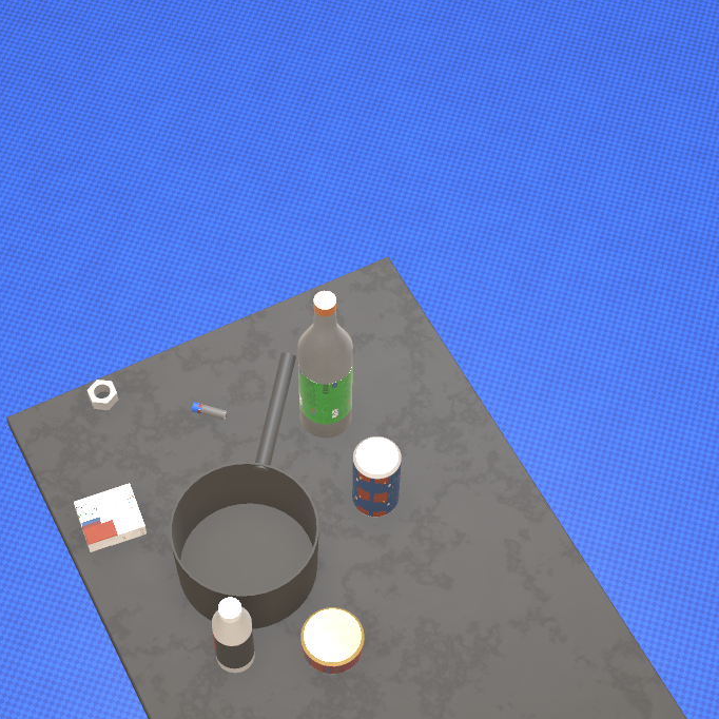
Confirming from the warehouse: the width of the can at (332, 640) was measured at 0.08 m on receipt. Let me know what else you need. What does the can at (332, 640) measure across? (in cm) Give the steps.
Physical size ≈ 8.0 cm (from the question)
Answer: 8.0 cm
